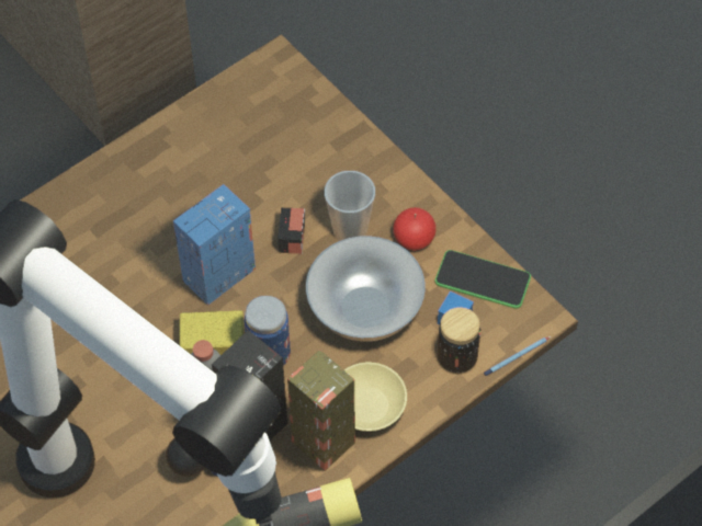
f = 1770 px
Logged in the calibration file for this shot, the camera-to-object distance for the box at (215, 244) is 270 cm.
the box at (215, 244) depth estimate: 270 cm.
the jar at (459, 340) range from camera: 266 cm.
